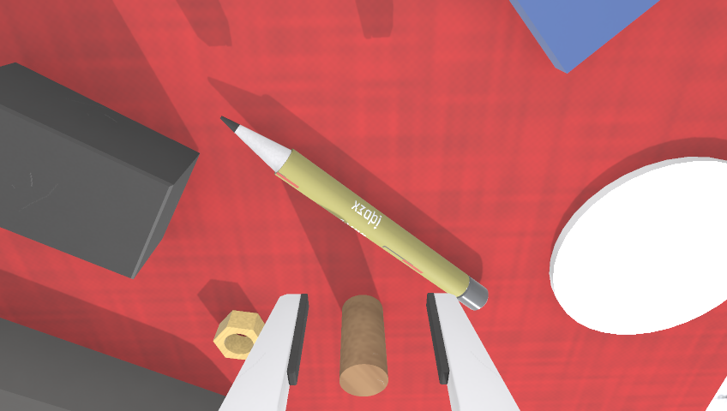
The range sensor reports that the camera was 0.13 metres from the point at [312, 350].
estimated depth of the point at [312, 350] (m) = 0.13
